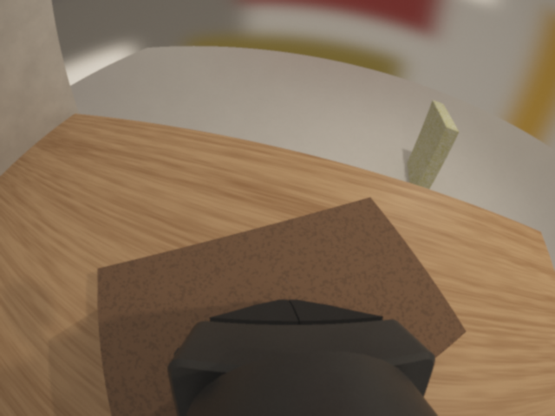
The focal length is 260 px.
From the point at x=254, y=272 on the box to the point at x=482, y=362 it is 241 mm.
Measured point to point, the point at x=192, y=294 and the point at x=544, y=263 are 476 mm apart.
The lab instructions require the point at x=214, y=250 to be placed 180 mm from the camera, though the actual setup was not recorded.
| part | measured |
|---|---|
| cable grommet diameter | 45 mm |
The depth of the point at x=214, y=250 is 188 mm.
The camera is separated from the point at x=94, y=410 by 126 mm.
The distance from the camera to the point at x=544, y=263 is 242 mm.
